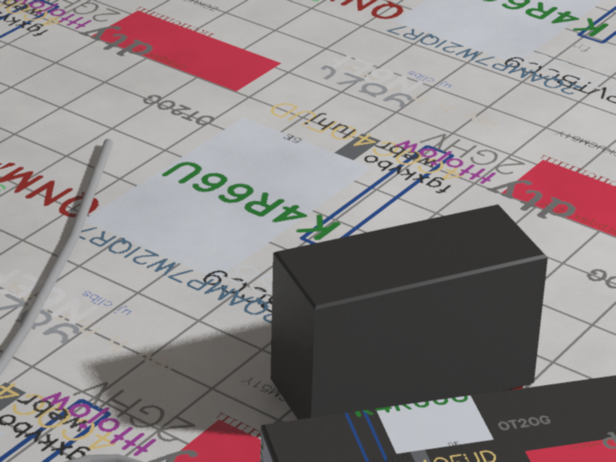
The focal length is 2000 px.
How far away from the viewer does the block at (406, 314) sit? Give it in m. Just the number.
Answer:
0.759
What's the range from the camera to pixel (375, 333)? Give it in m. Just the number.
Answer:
0.757
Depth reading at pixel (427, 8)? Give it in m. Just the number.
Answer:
1.088
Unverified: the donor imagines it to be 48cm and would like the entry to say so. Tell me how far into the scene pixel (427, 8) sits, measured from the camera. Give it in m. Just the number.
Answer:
1.088
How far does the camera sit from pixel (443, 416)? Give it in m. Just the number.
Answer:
0.51
